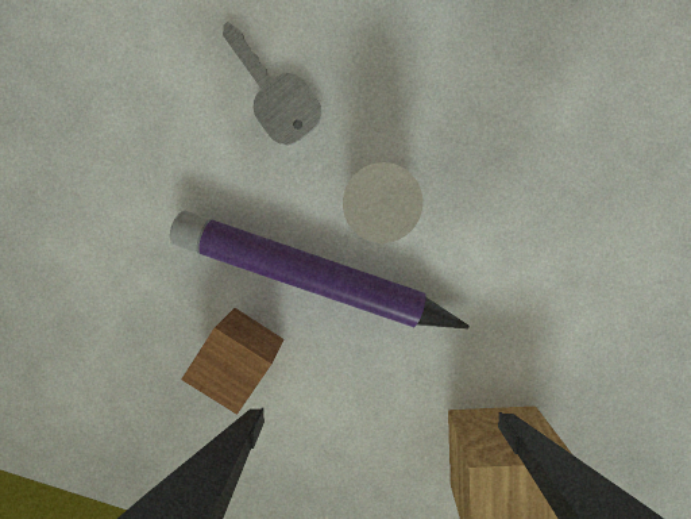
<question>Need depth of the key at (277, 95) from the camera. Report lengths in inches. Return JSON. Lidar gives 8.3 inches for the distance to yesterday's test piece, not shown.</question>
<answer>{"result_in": 6.7}</answer>
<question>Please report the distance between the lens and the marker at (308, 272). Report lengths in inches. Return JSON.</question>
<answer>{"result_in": 6.8}</answer>
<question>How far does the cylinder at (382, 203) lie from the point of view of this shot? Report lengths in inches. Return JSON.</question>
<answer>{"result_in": 5.4}</answer>
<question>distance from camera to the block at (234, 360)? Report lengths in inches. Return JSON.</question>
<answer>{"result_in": 6.6}</answer>
